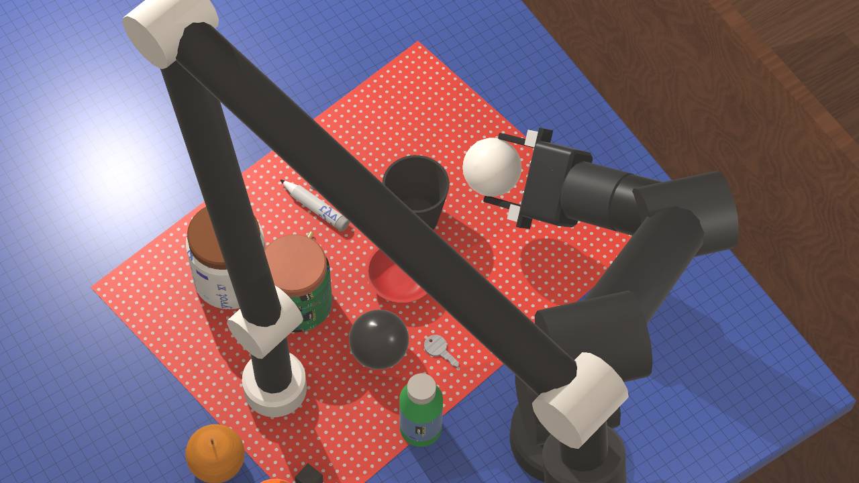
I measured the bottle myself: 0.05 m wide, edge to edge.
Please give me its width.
0.05 m
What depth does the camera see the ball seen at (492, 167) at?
2.16 m
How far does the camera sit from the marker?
2.28 m
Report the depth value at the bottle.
2.06 m
